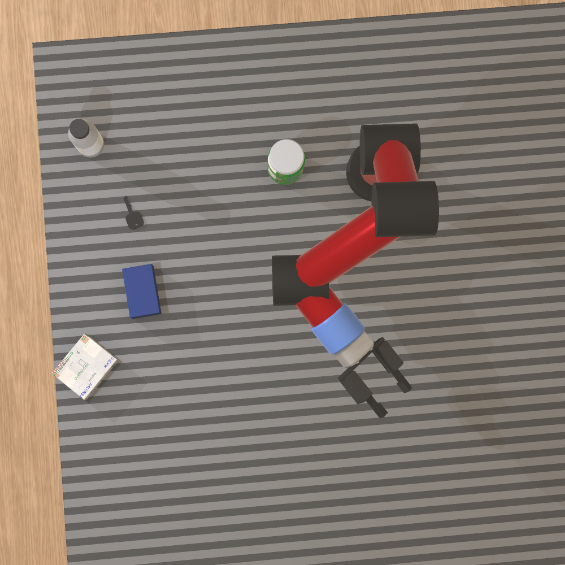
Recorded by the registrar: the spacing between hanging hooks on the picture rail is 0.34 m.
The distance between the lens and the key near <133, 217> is 1.76 m.
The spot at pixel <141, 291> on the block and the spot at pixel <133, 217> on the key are 0.13 m apart.
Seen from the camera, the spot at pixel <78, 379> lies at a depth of 1.71 m.
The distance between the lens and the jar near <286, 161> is 1.68 m.
